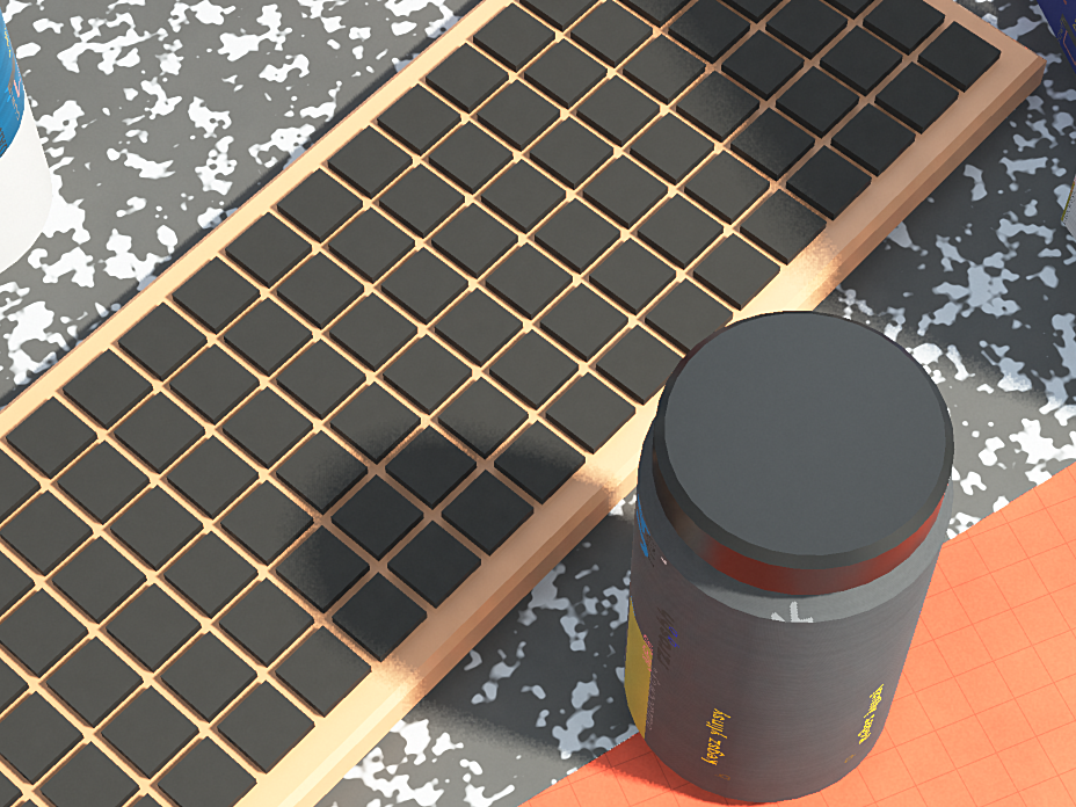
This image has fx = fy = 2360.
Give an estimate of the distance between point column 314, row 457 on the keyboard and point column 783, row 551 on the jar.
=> ~167 mm
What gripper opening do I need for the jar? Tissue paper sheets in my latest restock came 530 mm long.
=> Probably around 61 mm.
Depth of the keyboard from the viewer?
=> Somewhere near 582 mm.
